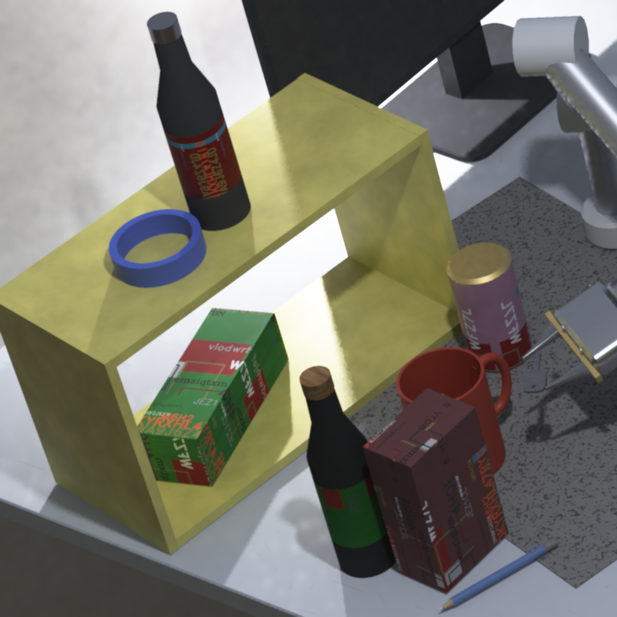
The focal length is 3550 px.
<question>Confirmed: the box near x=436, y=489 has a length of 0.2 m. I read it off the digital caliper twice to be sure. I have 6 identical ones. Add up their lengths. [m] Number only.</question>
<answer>1.2</answer>
